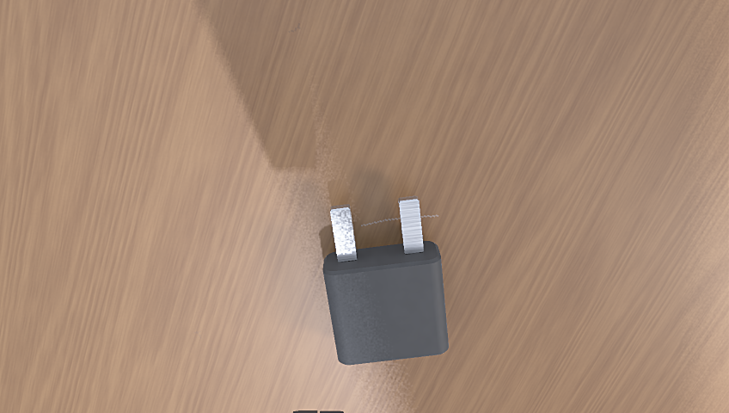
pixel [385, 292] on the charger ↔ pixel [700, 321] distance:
120 millimetres
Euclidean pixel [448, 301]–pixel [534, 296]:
31 millimetres
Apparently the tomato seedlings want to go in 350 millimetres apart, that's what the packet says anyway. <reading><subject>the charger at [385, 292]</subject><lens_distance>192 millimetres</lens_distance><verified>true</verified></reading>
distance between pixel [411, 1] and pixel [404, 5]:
2 millimetres
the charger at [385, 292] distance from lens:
192 millimetres
